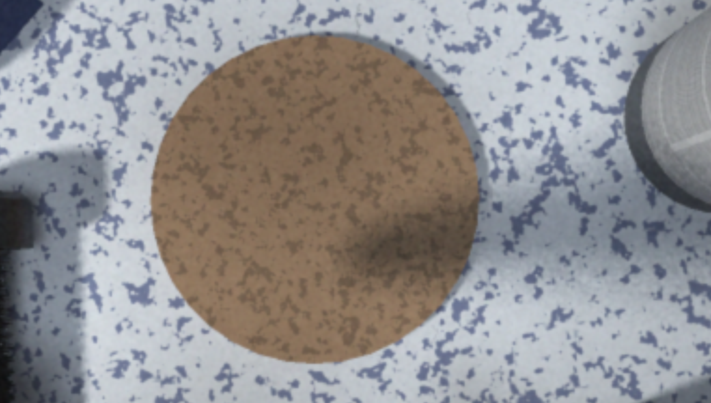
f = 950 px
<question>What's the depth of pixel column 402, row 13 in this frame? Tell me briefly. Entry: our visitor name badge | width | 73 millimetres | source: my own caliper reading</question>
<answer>Somewhere near 258 millimetres.</answer>
